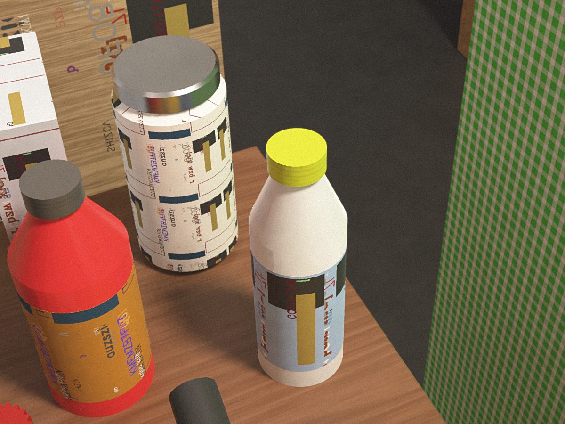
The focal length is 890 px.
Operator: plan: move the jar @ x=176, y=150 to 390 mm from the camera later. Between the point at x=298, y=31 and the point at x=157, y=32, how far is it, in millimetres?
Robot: 1446 mm
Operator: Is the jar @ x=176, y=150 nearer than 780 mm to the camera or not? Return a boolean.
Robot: true
